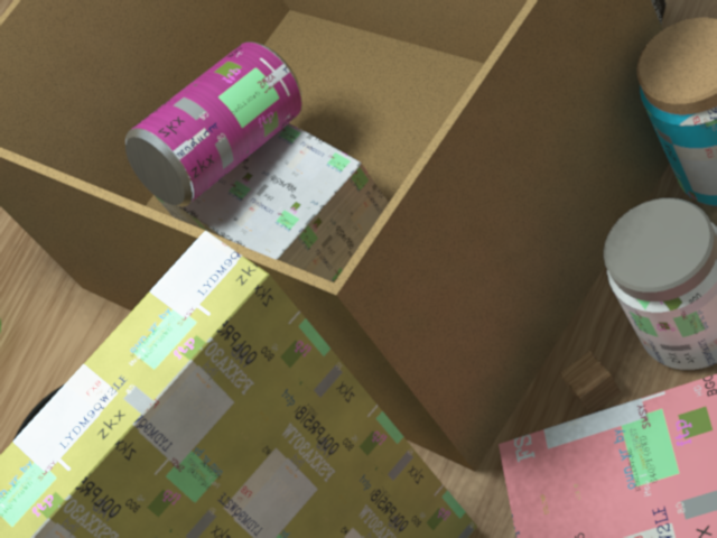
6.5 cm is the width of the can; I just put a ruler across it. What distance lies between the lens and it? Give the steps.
Real size = 6.5 cm (as stated)
Opposite edges: (186, 86), (243, 160)
Apparent size = √((243 − 186)² + (160 − 86)²) = 93 px
Focal length ≈ 1650 px
Distance from the camera = focal length × real size / apparent size = 1650 × 6.5 / 93 = 115.3 cm
